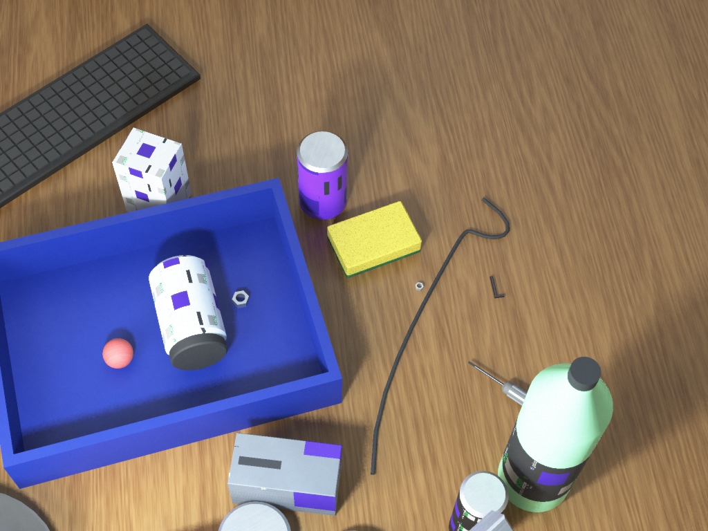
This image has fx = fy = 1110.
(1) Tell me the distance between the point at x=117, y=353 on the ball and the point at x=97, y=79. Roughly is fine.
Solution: About 46 cm.
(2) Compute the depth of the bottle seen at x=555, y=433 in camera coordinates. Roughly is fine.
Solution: About 111 cm.
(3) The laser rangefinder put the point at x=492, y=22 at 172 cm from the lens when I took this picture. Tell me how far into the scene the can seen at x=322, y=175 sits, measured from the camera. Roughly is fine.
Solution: About 143 cm.
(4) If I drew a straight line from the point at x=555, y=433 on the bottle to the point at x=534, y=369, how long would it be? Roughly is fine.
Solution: About 30 cm.
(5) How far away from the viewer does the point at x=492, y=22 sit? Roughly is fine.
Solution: 172 cm.
